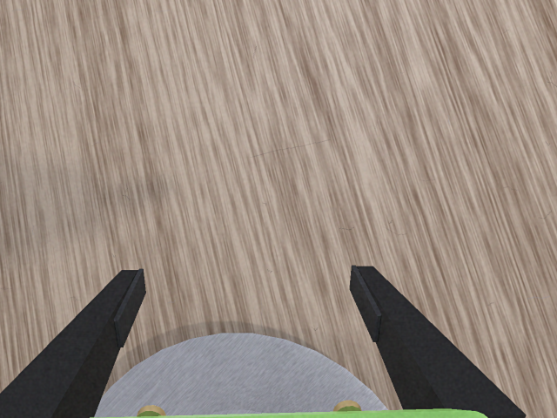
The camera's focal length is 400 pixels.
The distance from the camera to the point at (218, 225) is 11.9in.
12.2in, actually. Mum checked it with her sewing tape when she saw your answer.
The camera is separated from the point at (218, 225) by 12.2in.
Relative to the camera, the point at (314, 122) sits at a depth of 12.6in.
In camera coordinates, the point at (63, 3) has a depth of 13.6in.
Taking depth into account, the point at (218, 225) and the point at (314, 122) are 4.4in apart.
